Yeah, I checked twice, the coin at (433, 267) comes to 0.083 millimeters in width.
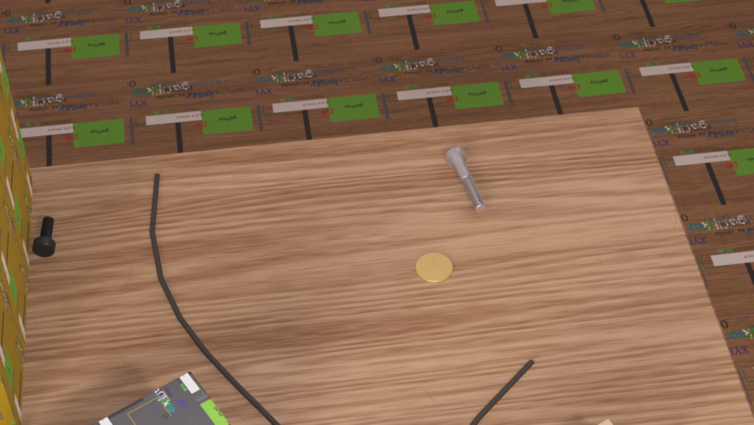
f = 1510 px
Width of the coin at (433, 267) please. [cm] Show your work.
0.083 millimeters can't be right, so I'll go by the picture.
Depth ≈ 101.6 cm
Endpoints: (415, 268), (452, 268)
Size in the image = 452 − 415 = 37 px
Real size = depth × size in the image ÷ focal length = 101.6 × 37 ÷ 1510 = 2.5 cm
